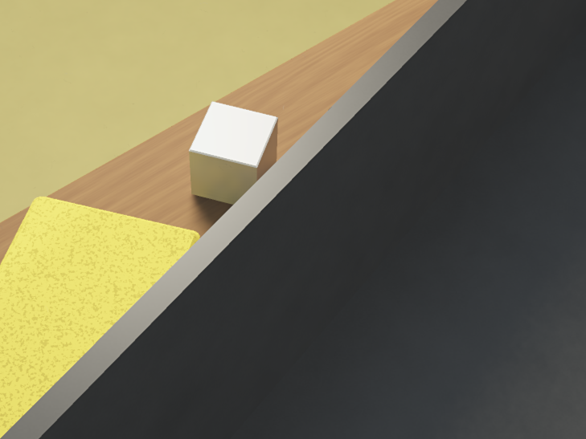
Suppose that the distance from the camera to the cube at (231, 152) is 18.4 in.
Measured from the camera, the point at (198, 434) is 15.2 in away.
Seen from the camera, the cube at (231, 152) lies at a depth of 18.4 in.
